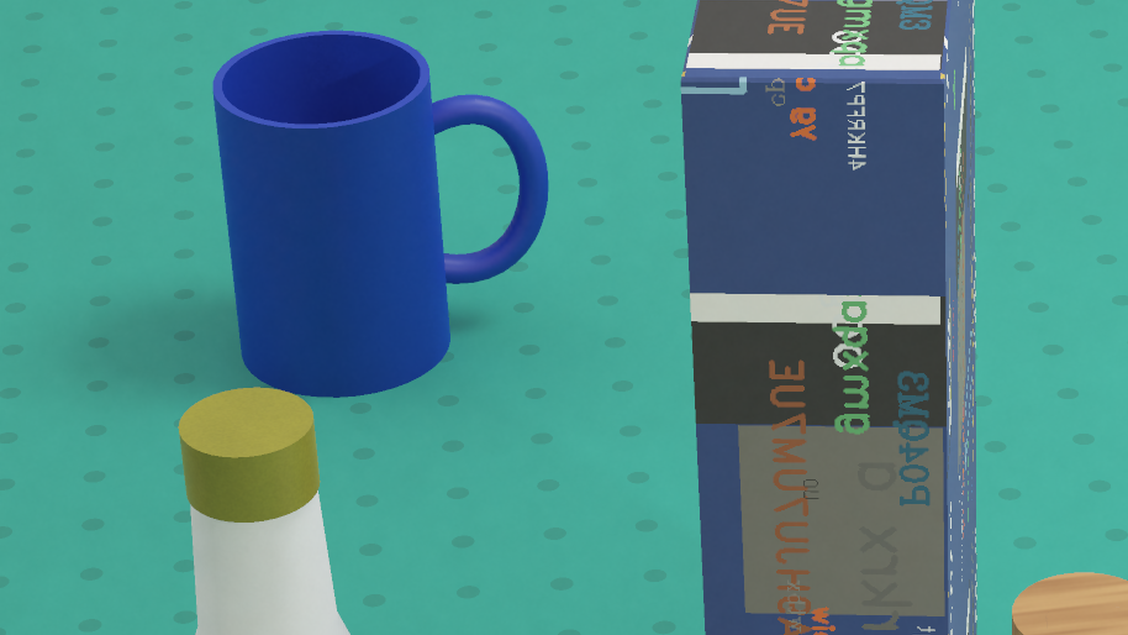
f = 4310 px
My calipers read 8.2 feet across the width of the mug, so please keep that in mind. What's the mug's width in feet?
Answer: About 0.3 feet, going by the photo. Is 8.2 feet a typo?
